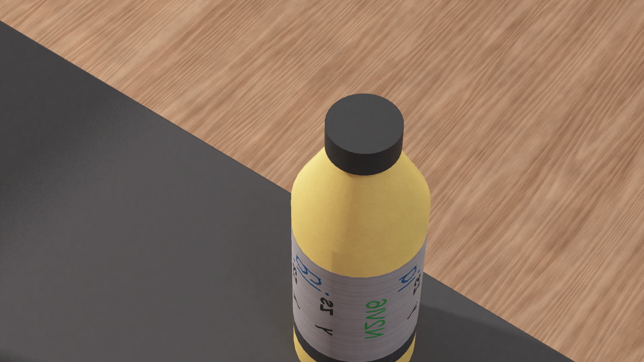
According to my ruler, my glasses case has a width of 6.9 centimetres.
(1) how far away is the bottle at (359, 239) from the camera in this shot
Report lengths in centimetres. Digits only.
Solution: 53
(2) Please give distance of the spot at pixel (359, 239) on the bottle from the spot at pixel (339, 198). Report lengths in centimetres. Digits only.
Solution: 1.9
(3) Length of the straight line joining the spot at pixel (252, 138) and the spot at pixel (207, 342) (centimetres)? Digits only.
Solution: 128.9
